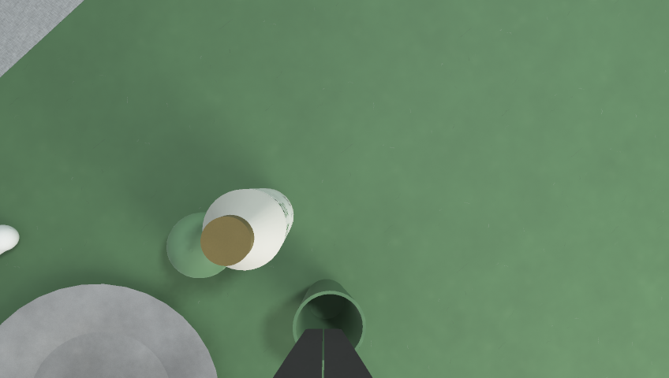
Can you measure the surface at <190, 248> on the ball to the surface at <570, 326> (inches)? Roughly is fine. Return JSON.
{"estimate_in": 17}
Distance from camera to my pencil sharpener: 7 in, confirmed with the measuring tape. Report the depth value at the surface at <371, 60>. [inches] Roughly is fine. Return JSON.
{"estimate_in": 17}
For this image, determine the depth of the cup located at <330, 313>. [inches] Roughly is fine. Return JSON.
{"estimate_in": 16}
